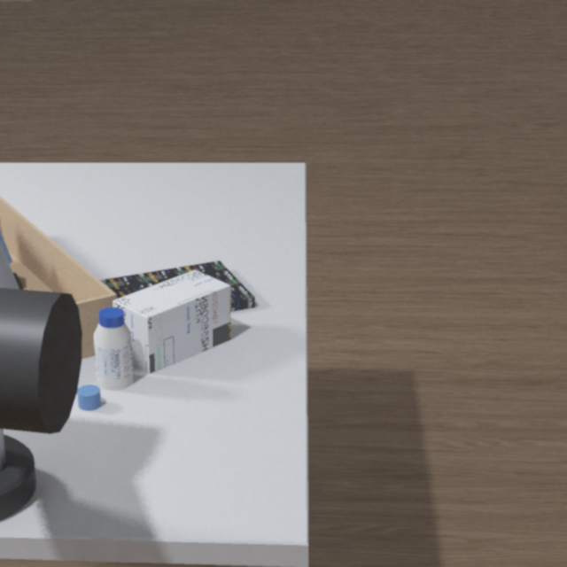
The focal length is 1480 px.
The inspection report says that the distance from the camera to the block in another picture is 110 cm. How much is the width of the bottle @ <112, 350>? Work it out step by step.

Distance from the camera: about 170.4 cm
Endpoints: (95, 349), (131, 348)
Apparent size = sqrt((131 - 95)^2 + (349 - 348)^2) = 36 px
Real size = distance from the camera * apparent size / focal length = 170.4 * 36 / 1480 = 4.1 cm
